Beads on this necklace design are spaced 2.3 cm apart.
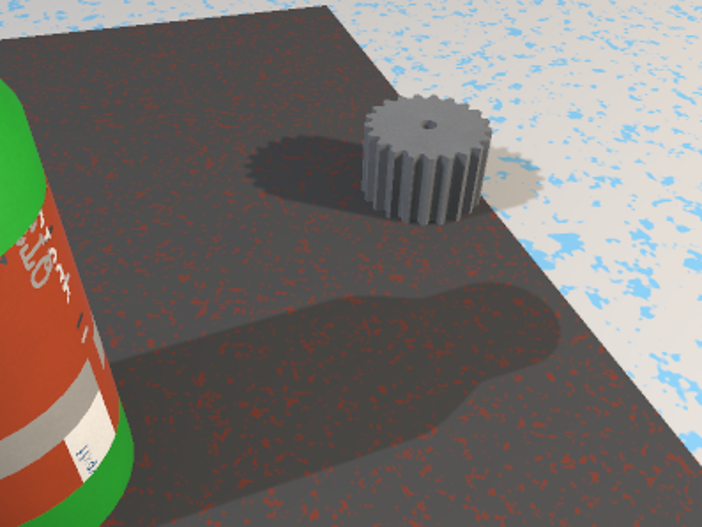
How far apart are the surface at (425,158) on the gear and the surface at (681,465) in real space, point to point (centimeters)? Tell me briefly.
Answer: Roughly 10.4 cm in a straight line.
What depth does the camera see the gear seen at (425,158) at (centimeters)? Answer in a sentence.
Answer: I'd say 20 cm.
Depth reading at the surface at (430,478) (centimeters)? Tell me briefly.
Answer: Maybe 14.6 cm.
